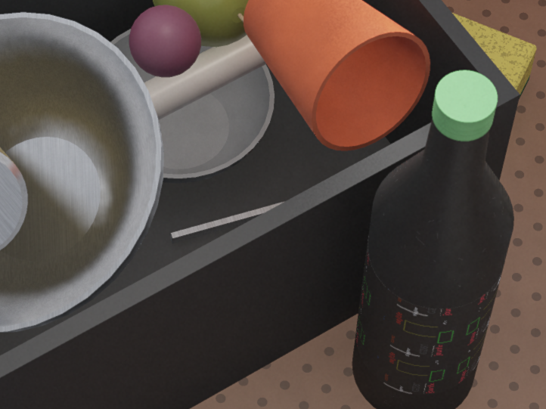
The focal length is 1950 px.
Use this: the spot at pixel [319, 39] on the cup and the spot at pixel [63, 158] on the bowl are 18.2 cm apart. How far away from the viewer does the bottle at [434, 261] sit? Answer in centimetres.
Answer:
102.9 cm.
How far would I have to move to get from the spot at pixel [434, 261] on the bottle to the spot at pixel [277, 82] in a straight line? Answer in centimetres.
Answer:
32 cm.
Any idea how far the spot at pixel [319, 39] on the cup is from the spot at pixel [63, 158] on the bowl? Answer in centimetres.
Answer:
18.2 cm.
